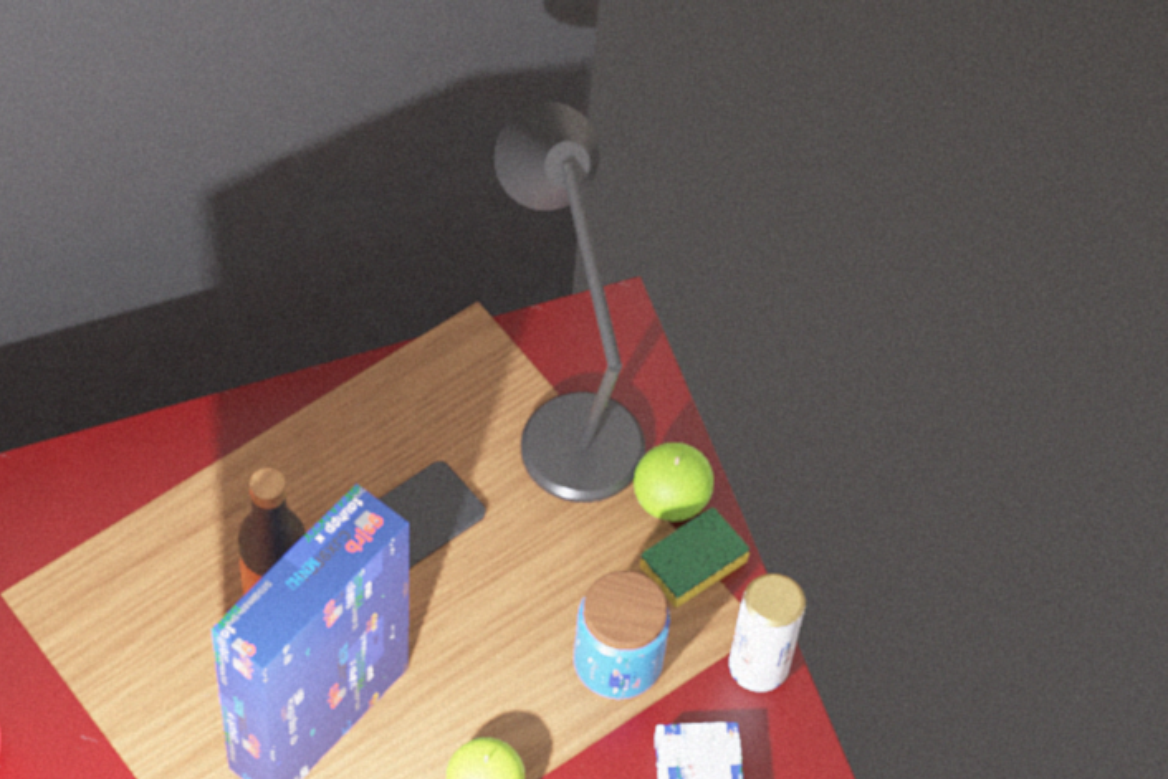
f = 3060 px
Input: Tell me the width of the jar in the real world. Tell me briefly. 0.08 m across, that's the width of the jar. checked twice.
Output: 0.08 m
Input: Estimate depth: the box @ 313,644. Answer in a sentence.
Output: It's 2.59 m away.
